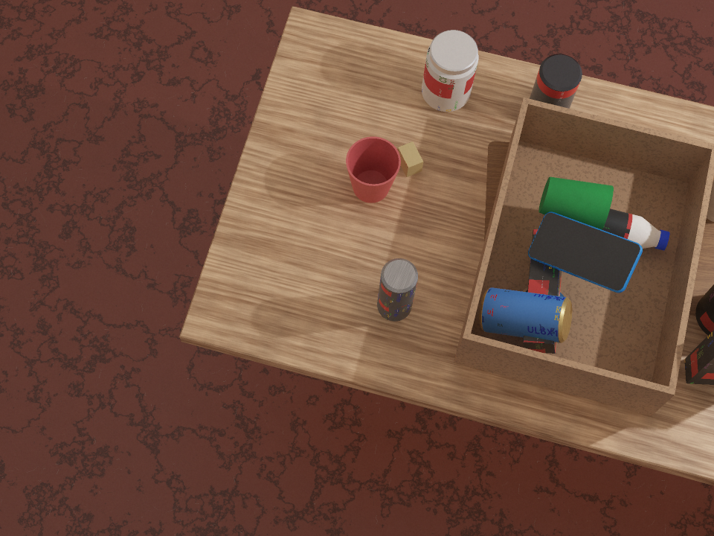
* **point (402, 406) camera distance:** 2.44 m.
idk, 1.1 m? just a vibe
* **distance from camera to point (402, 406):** 2.44 m.
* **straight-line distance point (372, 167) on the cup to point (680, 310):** 0.52 m.
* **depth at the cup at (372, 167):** 1.83 m.
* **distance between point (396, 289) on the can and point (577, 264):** 0.27 m.
